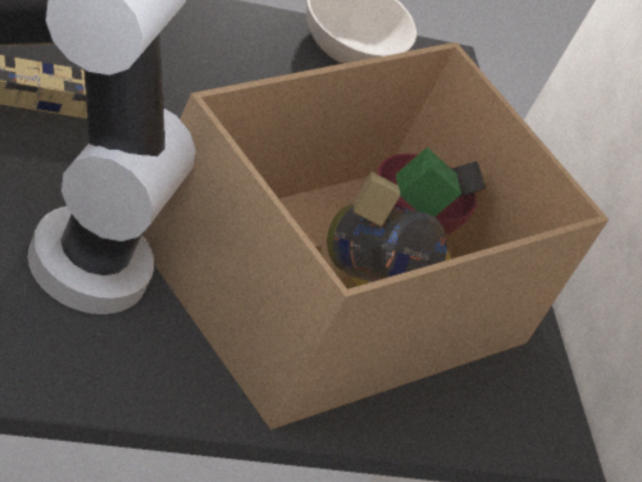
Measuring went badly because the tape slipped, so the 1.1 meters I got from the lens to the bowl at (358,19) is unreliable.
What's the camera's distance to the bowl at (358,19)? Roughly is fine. Close to 2.7 meters.
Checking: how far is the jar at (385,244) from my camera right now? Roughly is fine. 2.2 meters.
